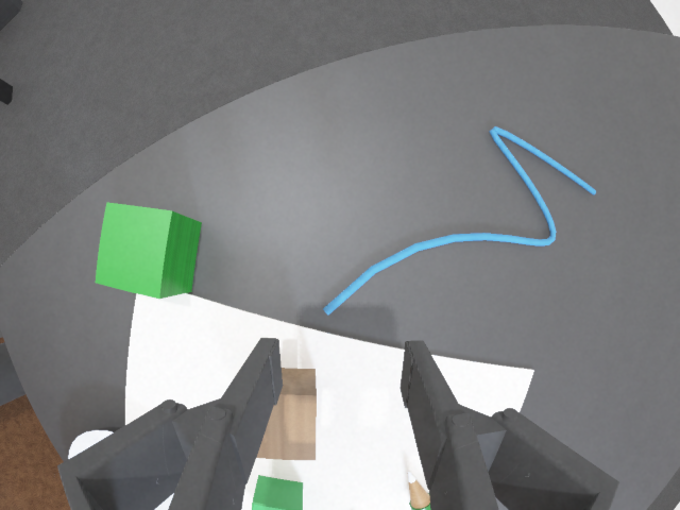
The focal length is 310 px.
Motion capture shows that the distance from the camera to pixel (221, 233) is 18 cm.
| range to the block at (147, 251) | 13.3 cm |
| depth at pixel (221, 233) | 18 cm |
